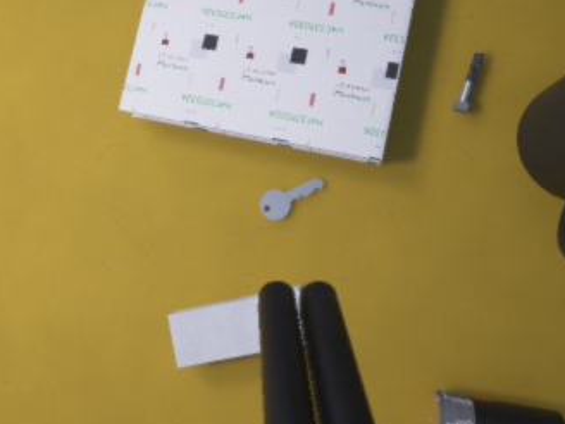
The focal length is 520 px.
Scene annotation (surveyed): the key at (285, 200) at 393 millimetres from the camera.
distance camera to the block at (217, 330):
377 millimetres
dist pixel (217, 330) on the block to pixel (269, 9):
236 millimetres
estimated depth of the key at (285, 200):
393 millimetres
